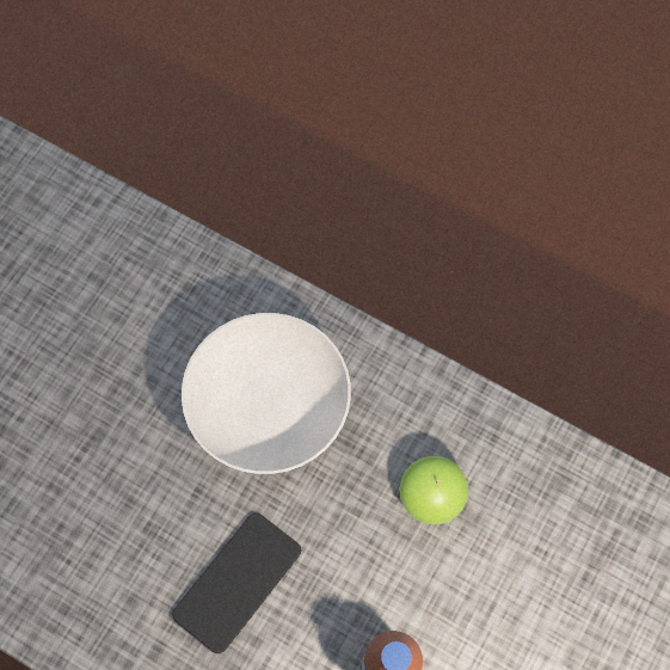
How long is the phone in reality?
About 6 inches.
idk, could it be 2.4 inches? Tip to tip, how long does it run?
6 inches.
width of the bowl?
Probably around 7.8 inches.
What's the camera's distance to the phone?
The phone sits about 48.6 inches away.
